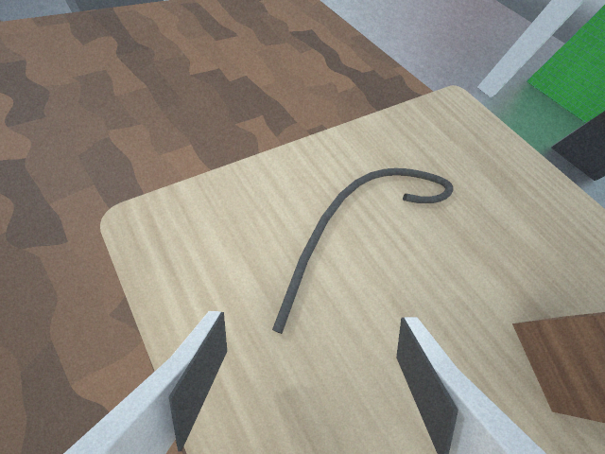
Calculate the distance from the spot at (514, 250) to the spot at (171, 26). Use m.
0.404 m
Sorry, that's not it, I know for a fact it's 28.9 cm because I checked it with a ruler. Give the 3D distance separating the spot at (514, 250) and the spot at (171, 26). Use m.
0.289 m
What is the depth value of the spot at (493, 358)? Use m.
0.117 m
